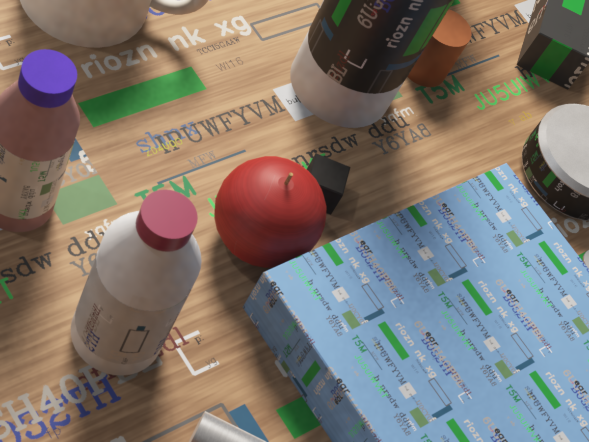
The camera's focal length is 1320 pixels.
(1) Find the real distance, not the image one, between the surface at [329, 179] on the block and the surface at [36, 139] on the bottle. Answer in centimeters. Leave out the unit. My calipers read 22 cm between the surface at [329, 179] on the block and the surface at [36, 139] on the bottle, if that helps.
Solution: 22
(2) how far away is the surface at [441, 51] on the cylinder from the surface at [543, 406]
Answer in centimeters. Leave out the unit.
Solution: 28
